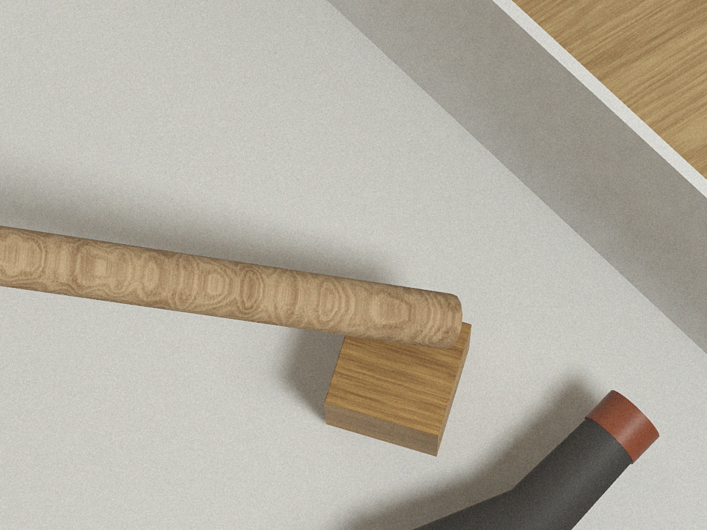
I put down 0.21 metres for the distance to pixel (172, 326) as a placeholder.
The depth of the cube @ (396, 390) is 1.55 metres.
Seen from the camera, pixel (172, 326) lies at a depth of 1.61 metres.
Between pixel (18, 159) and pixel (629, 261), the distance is 0.29 metres.
